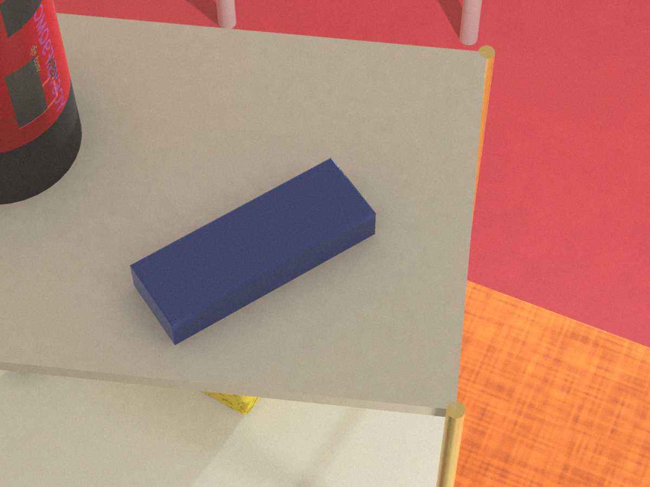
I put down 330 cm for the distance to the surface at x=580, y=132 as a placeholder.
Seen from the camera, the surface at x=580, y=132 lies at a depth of 242 cm.
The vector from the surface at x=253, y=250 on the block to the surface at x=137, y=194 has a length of 7 cm.
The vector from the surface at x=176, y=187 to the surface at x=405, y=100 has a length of 12 cm.
